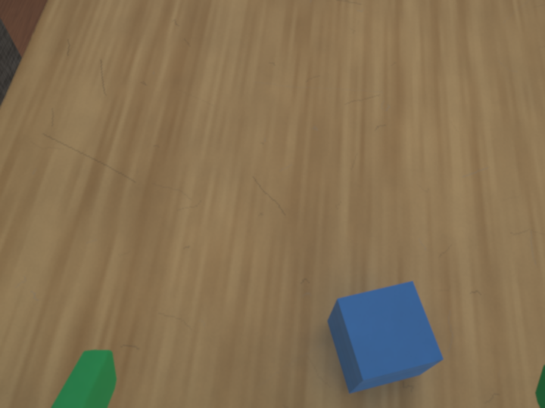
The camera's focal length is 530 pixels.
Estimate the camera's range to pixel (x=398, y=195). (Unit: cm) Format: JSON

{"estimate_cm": 21.1}

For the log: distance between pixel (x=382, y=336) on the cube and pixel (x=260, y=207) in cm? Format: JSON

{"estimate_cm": 7.2}

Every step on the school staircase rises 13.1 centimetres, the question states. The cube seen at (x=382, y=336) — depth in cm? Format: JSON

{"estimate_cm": 15.9}

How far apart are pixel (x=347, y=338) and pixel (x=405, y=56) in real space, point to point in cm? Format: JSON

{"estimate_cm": 14.6}

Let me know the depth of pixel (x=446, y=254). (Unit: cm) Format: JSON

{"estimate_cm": 20}

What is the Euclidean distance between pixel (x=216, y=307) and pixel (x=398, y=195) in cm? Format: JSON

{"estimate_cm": 8.5}

